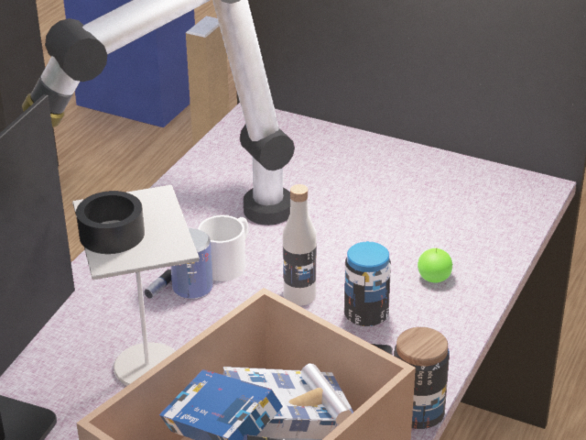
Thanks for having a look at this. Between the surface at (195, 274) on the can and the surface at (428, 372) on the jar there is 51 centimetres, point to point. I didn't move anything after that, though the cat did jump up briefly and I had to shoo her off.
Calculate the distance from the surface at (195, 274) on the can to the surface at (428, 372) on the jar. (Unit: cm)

51 centimetres

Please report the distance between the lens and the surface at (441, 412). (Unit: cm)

197 centimetres

